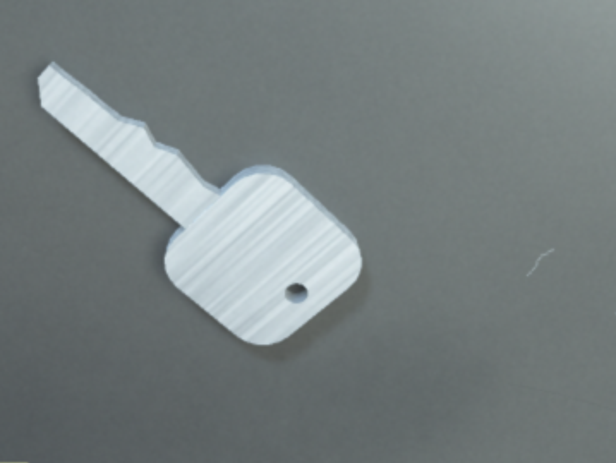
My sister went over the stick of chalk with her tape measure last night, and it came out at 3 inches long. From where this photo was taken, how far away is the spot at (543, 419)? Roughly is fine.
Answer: 6 inches.
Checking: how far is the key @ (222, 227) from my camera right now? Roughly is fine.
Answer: 5 inches.
